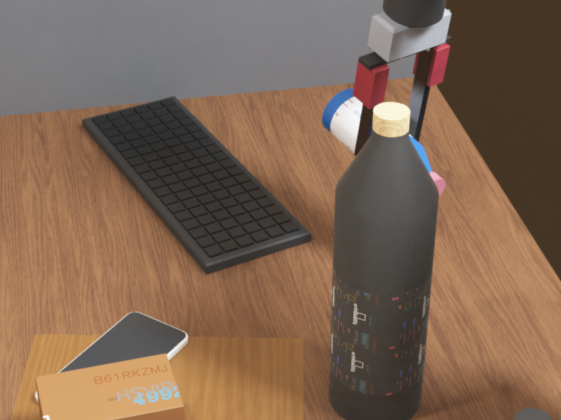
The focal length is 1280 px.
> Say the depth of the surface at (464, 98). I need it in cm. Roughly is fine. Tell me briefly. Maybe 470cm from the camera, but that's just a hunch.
The distance between the lens and the surface at (464, 98) is 306cm.
